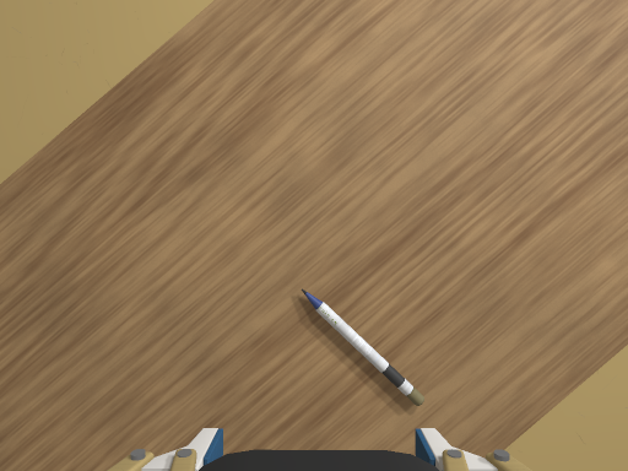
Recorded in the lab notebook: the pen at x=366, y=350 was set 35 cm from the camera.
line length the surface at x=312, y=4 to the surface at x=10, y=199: 31.5 cm
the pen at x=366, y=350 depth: 35 cm
